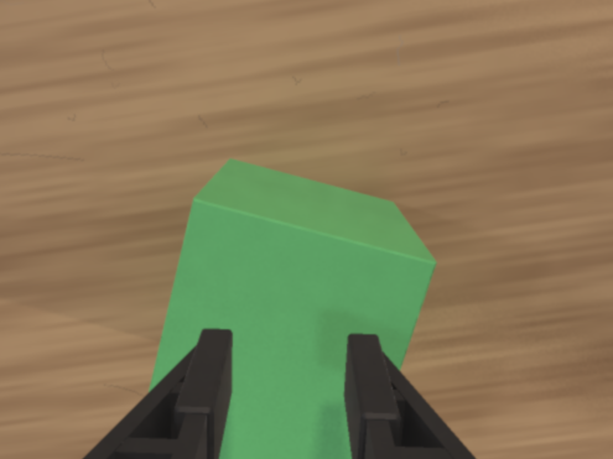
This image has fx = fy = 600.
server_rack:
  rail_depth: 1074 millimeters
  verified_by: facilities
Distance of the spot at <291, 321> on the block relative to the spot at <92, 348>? 97 millimeters
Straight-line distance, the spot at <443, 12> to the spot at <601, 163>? 64 millimeters
